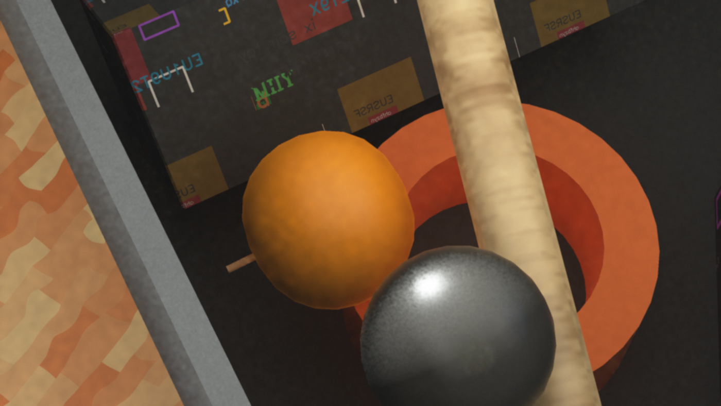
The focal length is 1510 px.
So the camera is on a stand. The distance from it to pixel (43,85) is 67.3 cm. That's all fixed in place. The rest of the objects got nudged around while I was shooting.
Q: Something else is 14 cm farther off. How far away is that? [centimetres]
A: 81.3 cm.
